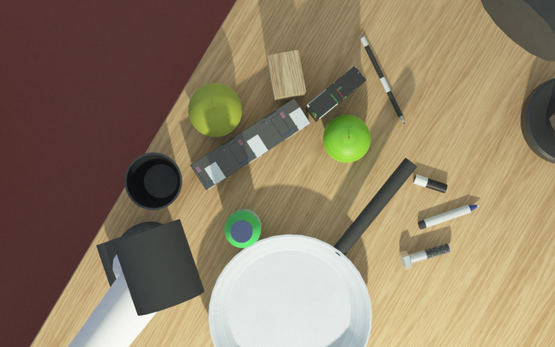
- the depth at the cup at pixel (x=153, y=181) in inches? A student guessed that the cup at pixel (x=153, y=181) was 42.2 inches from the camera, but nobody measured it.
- about 49.3 inches
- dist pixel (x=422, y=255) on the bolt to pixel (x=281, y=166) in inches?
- about 9.9 inches
